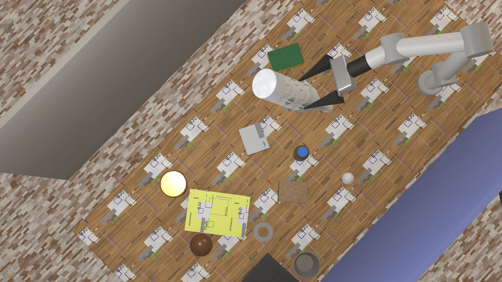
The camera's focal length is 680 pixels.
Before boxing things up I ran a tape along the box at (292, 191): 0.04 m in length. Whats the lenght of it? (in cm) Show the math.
True size ≈ 4.0 cm (given)
So the length is 4.0 cm.
